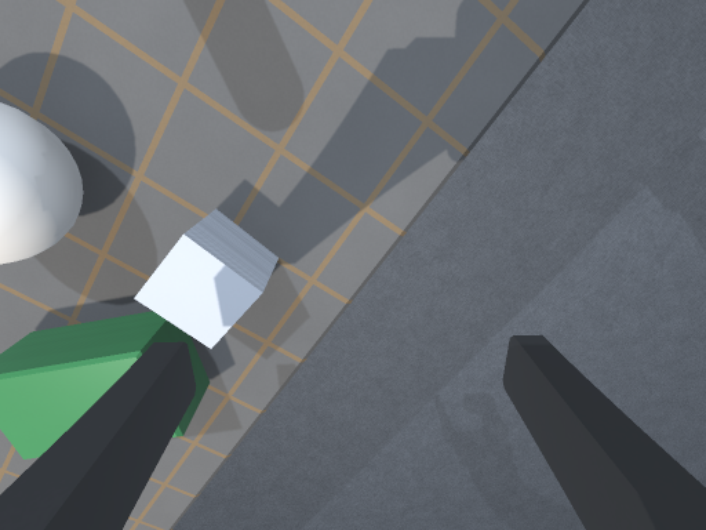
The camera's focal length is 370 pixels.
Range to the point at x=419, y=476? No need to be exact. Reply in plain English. The range from the camera to the point at x=419, y=476 is 149 cm.
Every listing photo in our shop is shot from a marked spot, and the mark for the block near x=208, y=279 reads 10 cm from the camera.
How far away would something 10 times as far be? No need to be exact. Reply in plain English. That comes to 100 cm.
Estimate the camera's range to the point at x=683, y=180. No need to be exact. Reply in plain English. The point at x=683, y=180 has a depth from the camera of 100 cm.
